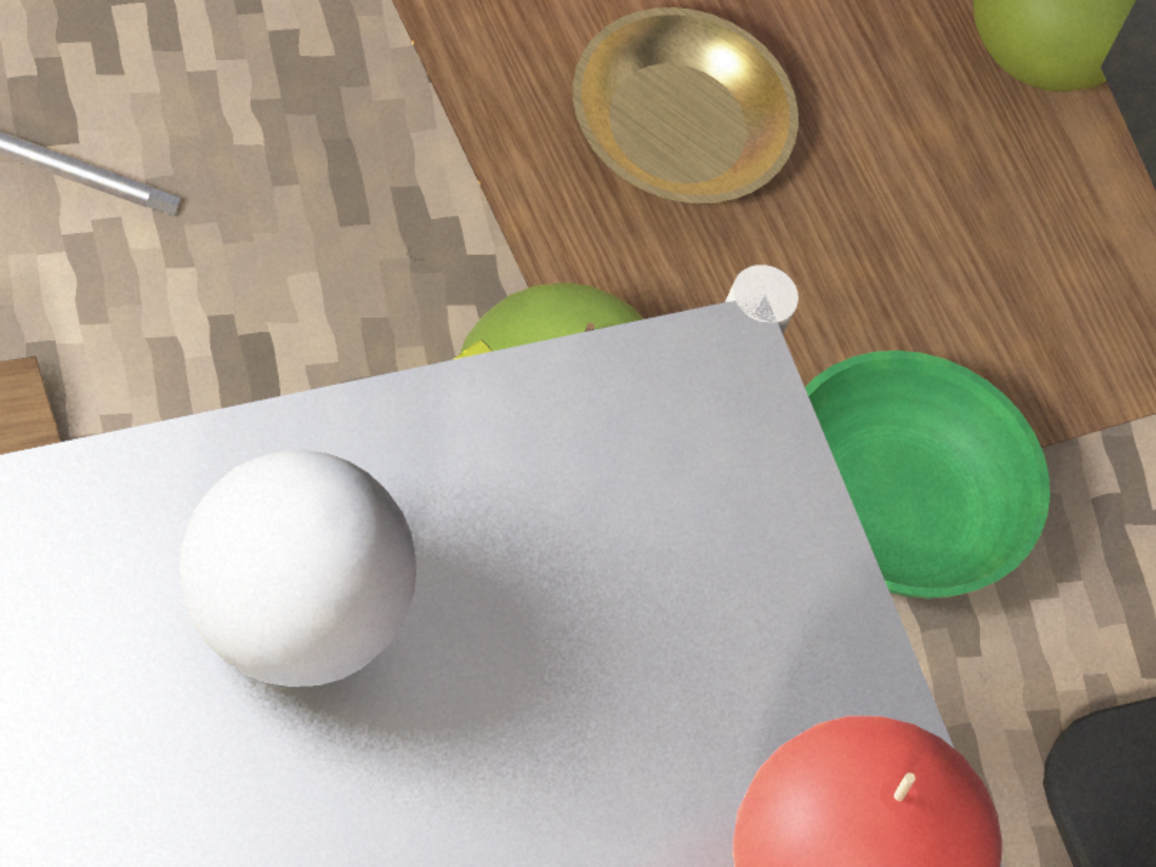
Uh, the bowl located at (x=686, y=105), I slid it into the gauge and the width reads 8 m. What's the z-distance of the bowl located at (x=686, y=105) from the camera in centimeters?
195 centimetres
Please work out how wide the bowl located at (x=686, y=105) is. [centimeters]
I think there's been a mix-up: it looks like 8 centimetres, not 8 m.
